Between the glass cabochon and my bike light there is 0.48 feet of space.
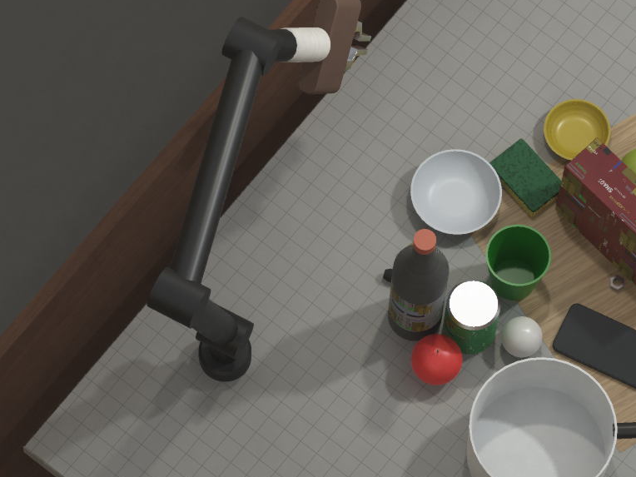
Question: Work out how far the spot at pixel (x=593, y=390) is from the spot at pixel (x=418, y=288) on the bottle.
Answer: 0.9 feet

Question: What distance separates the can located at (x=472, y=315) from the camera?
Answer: 16 feet

